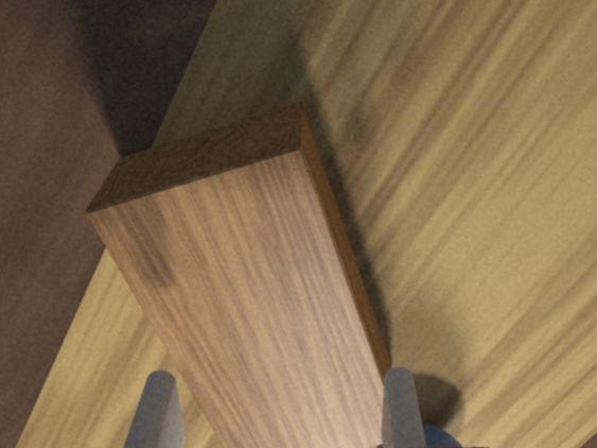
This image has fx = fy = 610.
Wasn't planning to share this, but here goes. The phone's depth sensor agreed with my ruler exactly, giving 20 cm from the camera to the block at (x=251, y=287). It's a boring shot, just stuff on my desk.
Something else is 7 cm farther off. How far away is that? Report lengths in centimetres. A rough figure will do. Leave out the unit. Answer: 27
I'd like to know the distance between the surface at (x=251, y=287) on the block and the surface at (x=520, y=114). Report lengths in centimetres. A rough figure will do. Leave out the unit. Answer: 11
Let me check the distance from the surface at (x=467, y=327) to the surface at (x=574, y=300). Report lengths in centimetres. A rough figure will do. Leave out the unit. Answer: 5
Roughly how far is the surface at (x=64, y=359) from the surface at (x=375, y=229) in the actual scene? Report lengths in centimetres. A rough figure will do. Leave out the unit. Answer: 15
